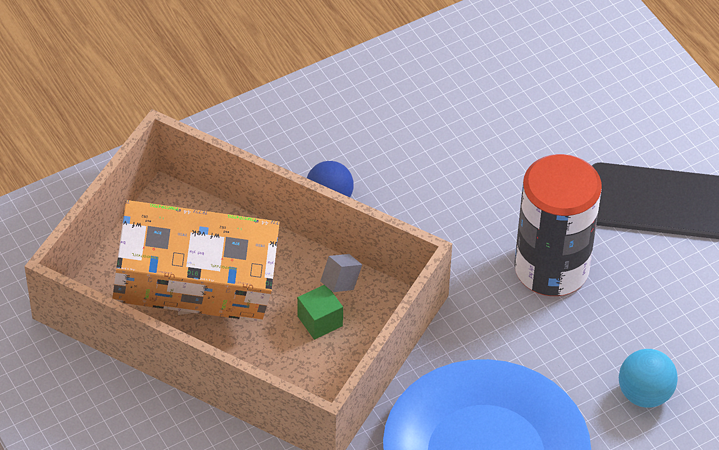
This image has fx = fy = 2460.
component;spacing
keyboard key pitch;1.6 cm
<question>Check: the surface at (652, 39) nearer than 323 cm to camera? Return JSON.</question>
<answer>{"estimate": true}</answer>
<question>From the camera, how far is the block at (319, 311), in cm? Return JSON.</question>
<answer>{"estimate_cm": 209}</answer>
